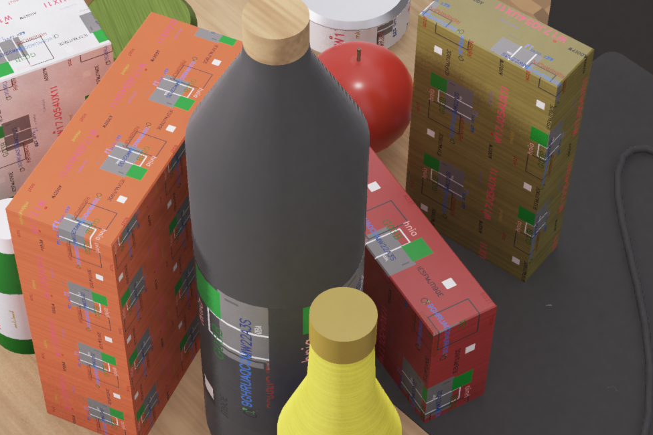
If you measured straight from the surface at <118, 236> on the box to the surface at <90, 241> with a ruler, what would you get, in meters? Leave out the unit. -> 0.014
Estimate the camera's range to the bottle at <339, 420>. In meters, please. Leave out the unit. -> 0.778
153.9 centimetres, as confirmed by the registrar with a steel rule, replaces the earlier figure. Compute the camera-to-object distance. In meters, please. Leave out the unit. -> 1.539
